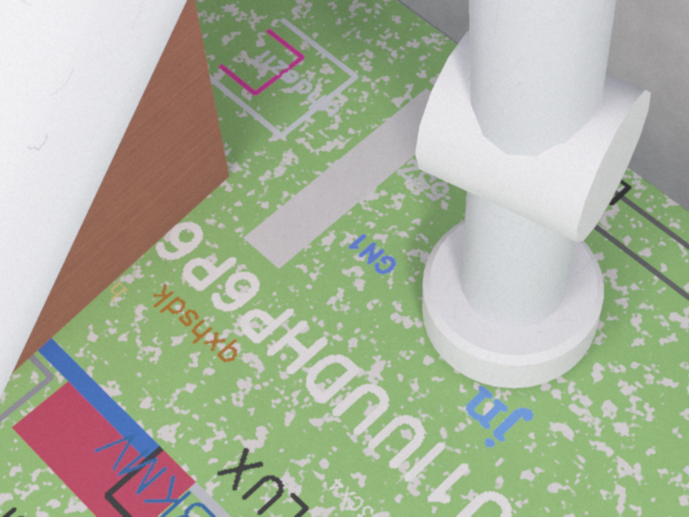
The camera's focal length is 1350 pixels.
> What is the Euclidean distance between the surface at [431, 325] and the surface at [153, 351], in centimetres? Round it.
About 16 cm
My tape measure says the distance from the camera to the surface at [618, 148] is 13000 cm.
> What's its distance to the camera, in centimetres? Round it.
Roughly 60 cm. The 13000 cm figure must have the wrong number or unit.
